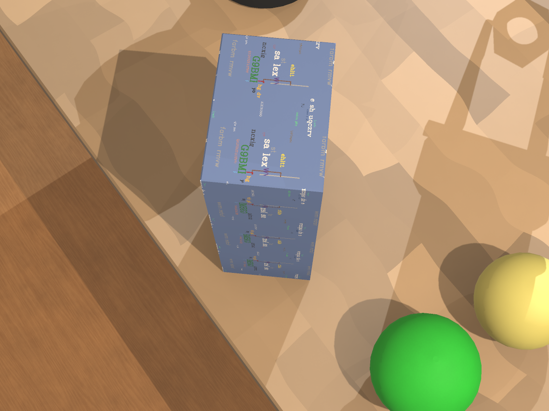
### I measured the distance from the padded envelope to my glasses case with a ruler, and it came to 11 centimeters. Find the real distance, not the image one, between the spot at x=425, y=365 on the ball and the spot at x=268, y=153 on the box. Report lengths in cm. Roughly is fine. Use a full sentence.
The vector from the spot at x=425, y=365 on the ball to the spot at x=268, y=153 on the box has a length of 17 centimeters.

